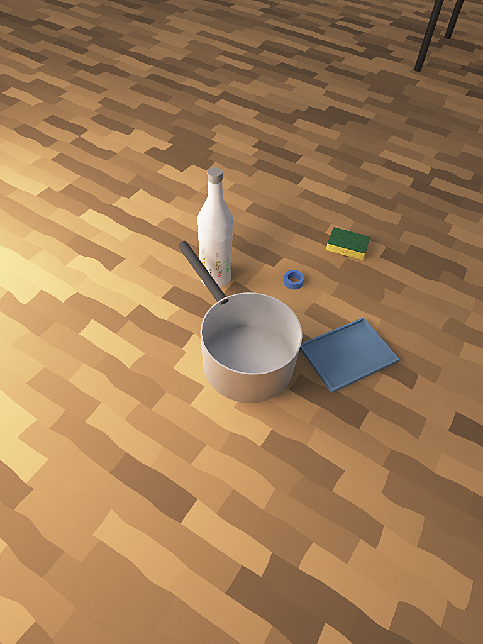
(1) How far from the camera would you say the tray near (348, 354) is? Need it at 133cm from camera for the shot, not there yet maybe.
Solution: 105cm
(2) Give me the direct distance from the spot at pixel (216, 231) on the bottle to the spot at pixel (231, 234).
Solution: 6cm
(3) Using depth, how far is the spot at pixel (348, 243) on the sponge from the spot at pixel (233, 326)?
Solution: 39cm
